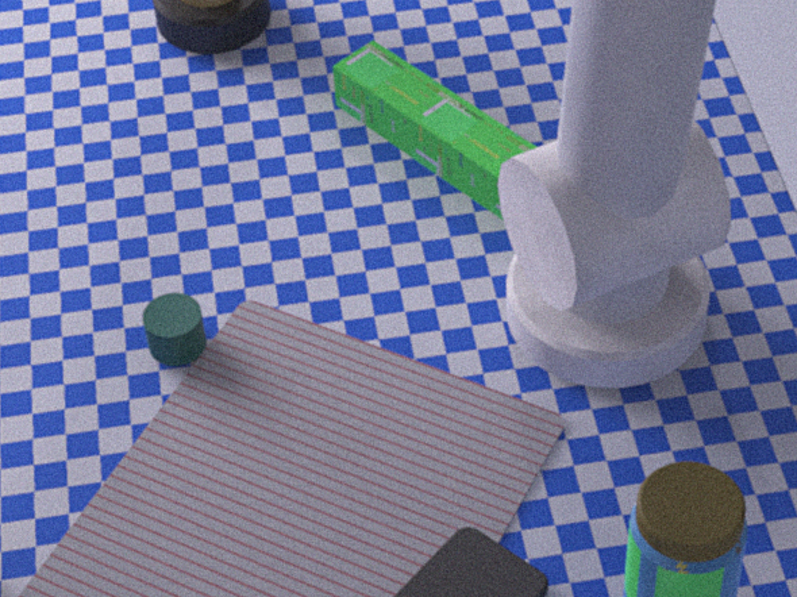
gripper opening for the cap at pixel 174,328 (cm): 4
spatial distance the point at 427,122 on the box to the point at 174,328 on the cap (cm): 25
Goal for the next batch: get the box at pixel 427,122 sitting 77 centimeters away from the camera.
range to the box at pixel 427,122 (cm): 133
